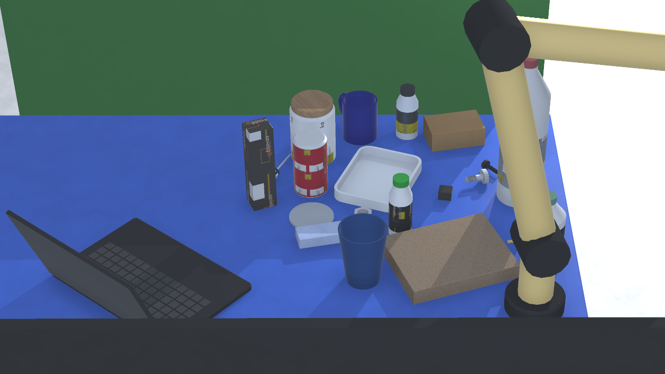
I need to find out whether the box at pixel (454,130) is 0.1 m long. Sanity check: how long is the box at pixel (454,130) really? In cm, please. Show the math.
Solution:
Depth ~ 286.8 cm
Endpoints: (424, 134), (484, 126)
Size in pixels = sqrt((484 - 424)**2 + (134 - 126)**2) = 61 px
Focal length ~ 1420 px
Real size = depth * size in pixels / focal length = 286.8 * 61 / 1420 = 12.3 cm
